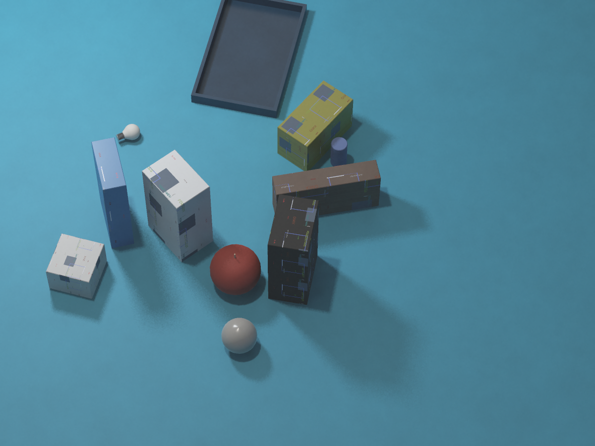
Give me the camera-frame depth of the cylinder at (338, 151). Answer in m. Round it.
Roughly 3 meters from the viewpoint.

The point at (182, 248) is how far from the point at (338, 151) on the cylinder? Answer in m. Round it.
It comes to 0.3 meters.

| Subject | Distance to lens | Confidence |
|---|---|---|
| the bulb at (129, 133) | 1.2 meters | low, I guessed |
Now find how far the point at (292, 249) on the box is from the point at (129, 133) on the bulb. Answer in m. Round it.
The distance is about 0.4 meters.

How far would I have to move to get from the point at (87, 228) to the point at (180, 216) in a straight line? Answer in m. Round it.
Approximately 0.2 meters.

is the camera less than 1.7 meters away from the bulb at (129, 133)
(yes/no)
no

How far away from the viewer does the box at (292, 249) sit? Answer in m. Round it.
Roughly 2.8 meters from the viewpoint.

